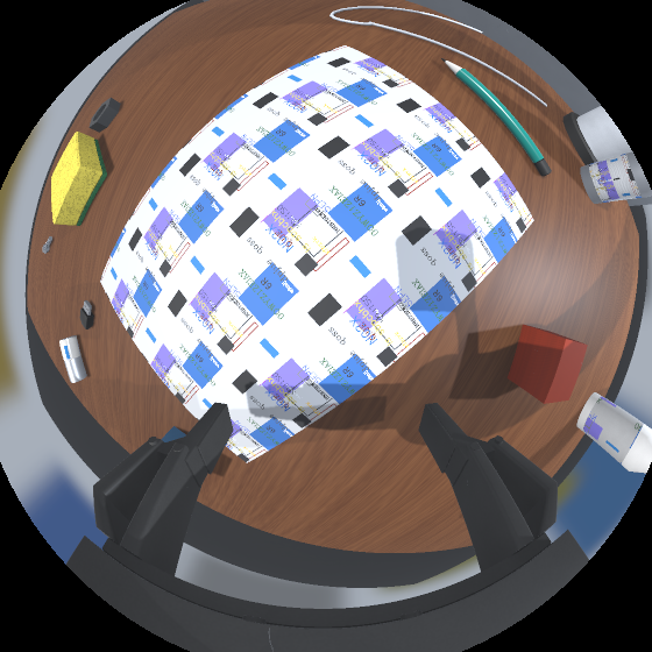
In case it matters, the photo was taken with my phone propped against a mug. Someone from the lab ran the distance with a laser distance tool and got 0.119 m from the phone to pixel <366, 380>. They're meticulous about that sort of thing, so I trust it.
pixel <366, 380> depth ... 0.119 m
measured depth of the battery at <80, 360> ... 0.127 m
